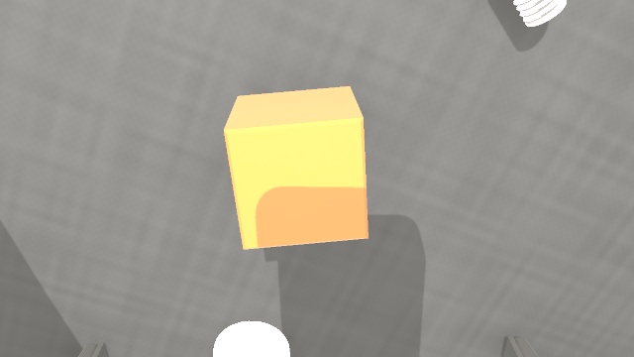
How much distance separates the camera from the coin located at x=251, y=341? 12.8 centimeters
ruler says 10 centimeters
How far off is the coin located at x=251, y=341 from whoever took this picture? 10 centimeters
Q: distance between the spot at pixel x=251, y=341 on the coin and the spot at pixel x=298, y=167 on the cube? 4.9 centimeters
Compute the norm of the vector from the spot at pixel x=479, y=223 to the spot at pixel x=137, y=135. 6.3 centimeters
